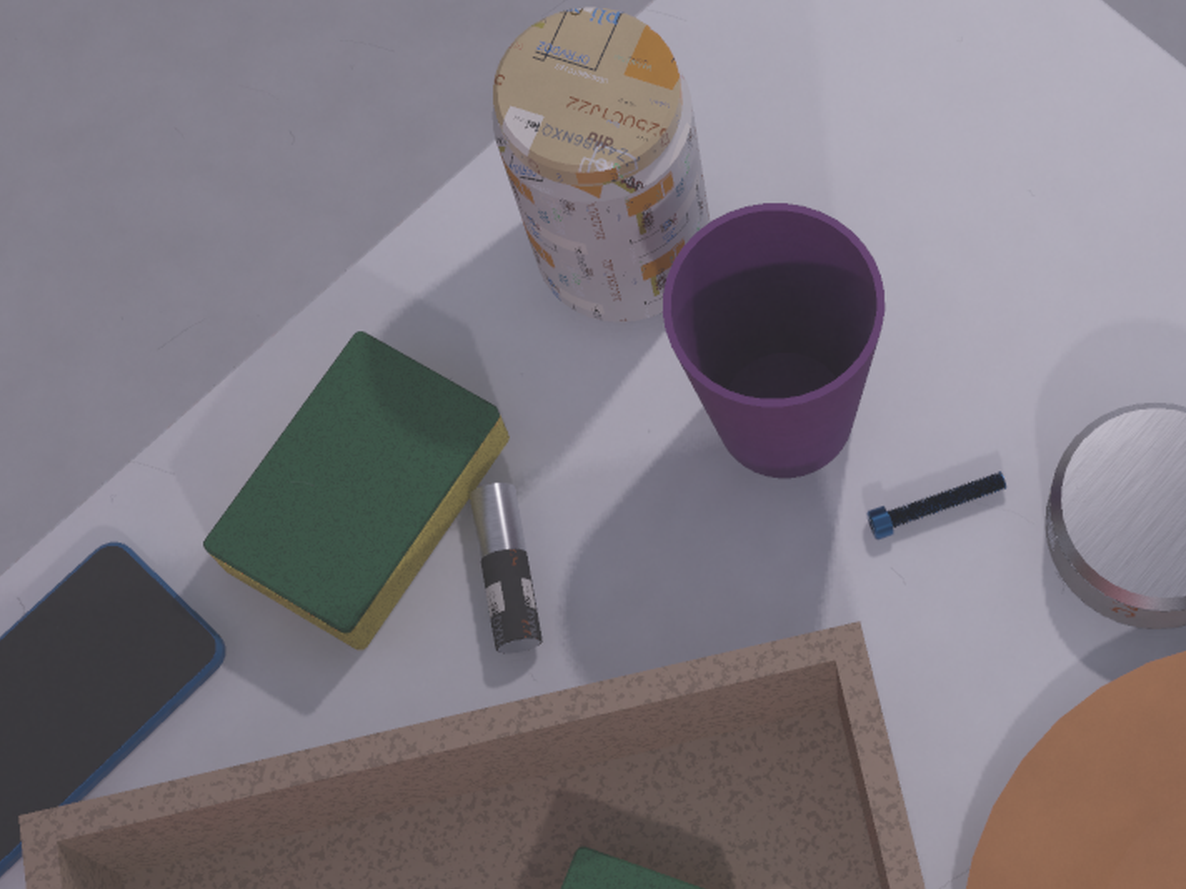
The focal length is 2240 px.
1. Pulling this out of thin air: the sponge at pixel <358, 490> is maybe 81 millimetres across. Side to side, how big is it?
Approx. 74 millimetres
